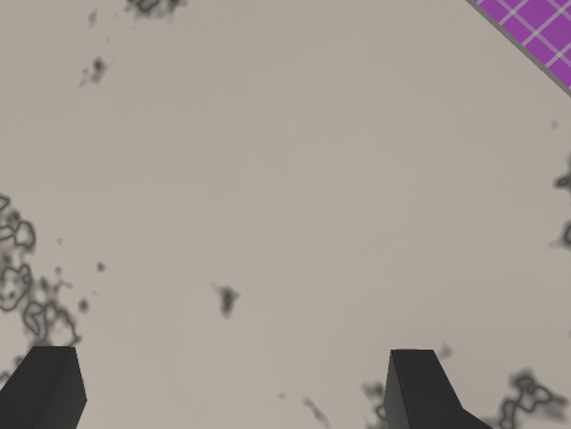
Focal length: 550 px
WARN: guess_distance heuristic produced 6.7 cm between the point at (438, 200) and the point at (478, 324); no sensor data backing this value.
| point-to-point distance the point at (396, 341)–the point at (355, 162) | 4.5 cm |
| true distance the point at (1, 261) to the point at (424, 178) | 12.5 cm |
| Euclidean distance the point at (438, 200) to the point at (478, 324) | 3 cm |
